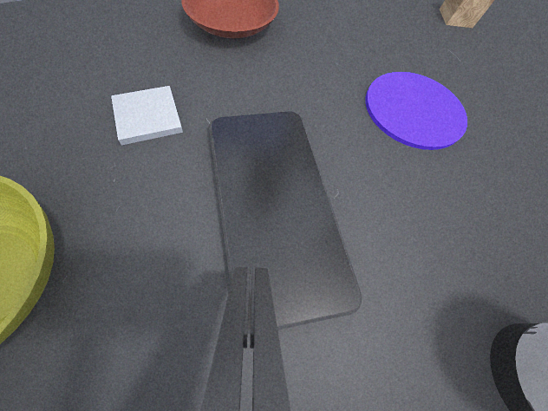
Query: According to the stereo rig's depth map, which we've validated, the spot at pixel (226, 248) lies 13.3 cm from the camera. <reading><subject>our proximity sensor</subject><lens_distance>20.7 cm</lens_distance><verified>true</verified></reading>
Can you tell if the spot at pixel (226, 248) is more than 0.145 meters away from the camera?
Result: No.
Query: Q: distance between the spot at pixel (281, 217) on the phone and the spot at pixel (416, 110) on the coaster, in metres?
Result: 0.141 meters.
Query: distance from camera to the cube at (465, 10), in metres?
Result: 0.254 meters.
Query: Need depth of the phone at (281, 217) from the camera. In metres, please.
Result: 0.144 meters.
